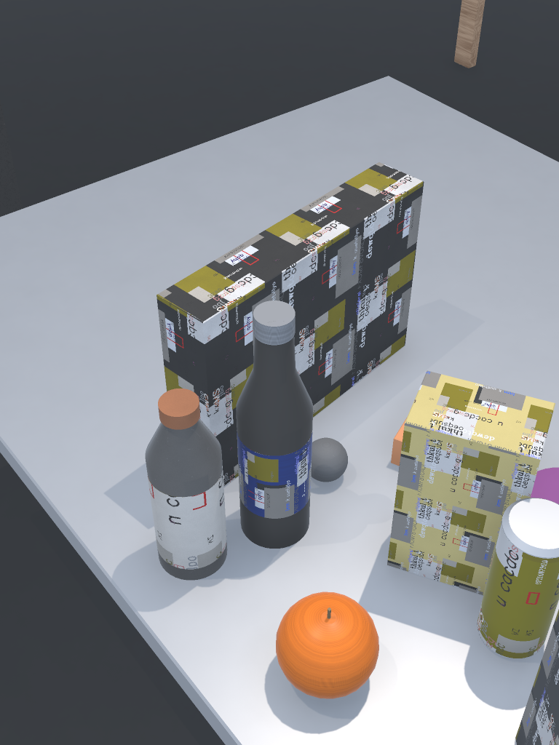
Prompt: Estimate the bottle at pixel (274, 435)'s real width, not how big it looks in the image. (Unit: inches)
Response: 2.3 inches

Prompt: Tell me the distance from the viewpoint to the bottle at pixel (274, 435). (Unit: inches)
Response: 28.5 inches

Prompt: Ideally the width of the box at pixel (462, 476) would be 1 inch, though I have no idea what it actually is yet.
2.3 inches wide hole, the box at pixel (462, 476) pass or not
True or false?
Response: false

